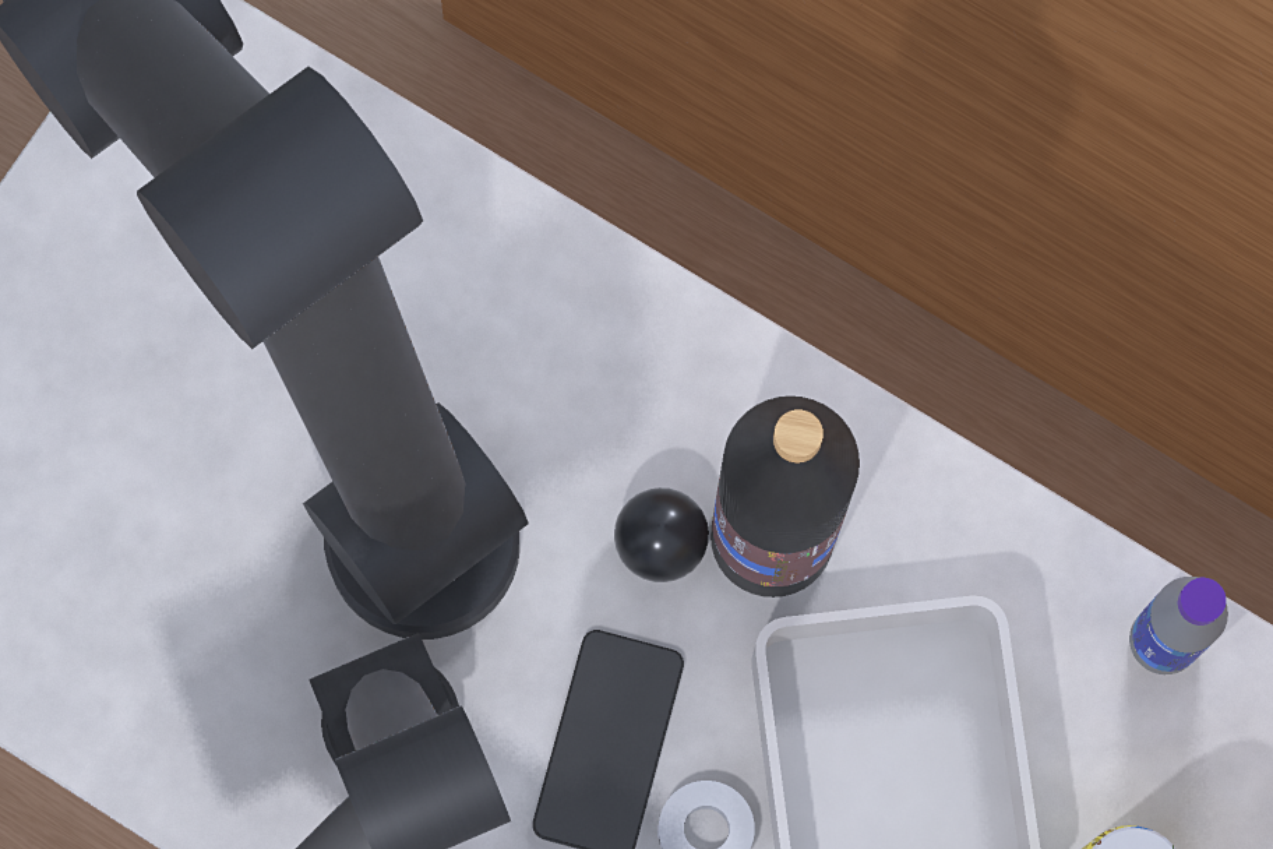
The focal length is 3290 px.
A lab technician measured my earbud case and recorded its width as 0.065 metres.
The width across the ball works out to 0.06 metres.
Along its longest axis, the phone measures 0.15 metres.
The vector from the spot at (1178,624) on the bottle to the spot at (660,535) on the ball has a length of 0.36 metres.
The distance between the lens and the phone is 2.3 metres.
